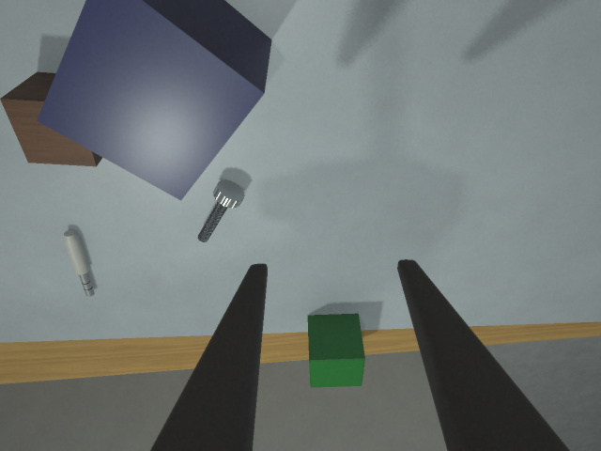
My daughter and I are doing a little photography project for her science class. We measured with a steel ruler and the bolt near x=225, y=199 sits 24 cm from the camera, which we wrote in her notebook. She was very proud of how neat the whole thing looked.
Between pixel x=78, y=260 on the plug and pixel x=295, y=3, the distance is 23.2 cm.
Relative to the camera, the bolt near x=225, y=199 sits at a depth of 24 cm.
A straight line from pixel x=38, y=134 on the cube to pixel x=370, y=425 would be 61.8 cm long.
